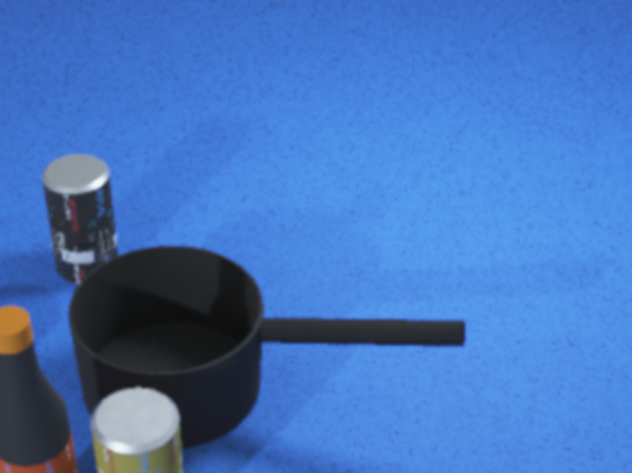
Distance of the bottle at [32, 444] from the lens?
75 centimeters.
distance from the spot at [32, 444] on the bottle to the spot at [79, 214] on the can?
I get 33.8 centimeters.
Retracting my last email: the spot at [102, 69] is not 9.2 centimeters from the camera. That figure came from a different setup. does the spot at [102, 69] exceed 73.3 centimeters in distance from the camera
yes
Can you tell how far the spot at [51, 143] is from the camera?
The spot at [51, 143] sits about 130.8 centimeters away.
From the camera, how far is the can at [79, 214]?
Approximately 104.1 centimeters.
